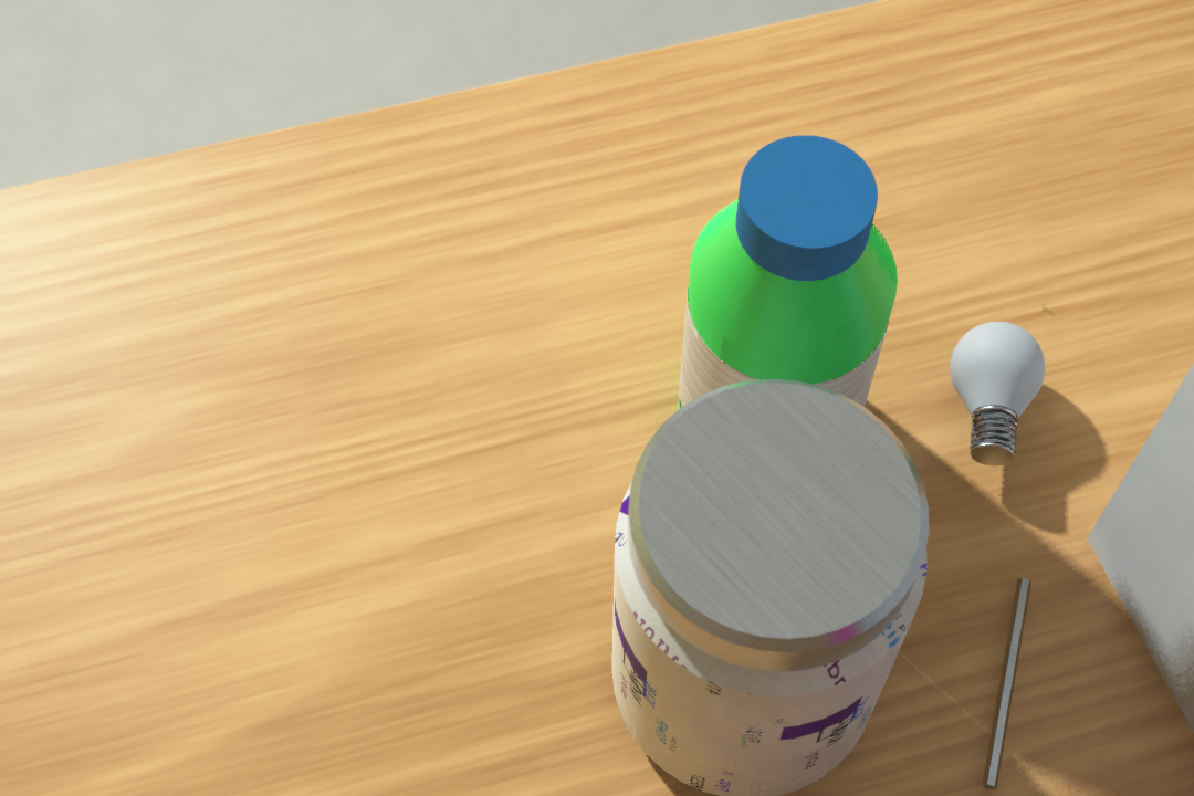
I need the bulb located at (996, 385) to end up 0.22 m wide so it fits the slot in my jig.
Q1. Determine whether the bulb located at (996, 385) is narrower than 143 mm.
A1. yep

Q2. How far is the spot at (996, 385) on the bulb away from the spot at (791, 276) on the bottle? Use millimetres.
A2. 98

